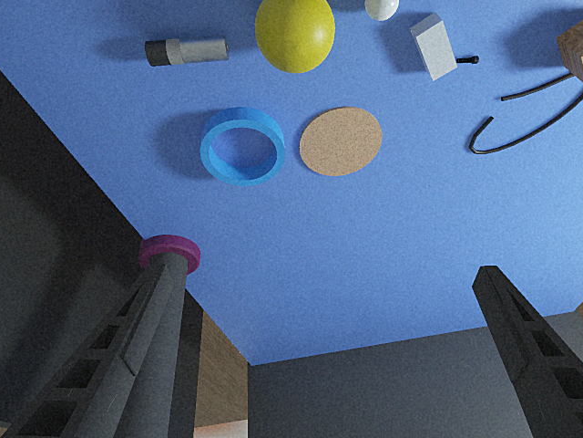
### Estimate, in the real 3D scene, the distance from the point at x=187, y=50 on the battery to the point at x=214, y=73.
4 centimetres

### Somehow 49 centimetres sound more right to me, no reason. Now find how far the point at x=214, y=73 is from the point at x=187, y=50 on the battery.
4 centimetres

